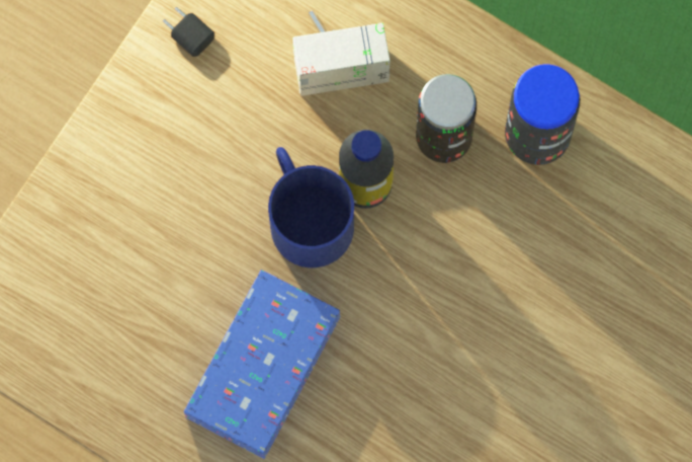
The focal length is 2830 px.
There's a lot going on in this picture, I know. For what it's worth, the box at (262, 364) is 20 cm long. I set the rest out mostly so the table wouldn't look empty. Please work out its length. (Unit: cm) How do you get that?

Actual size = 20.0 cm (your figure)
Answer: 20.0 cm
